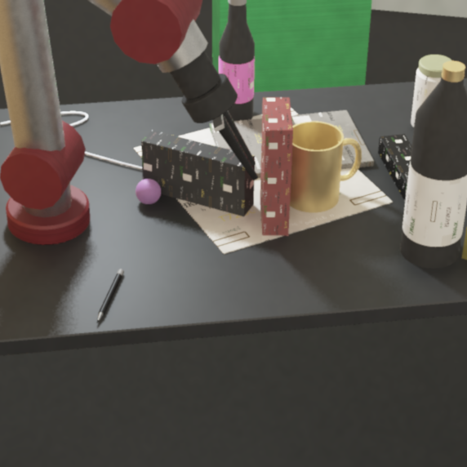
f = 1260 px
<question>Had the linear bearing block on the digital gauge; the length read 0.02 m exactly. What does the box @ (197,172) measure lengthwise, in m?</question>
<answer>0.18</answer>
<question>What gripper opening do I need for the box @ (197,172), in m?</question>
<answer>0.1</answer>
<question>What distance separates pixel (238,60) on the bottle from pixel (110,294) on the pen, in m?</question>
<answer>0.53</answer>
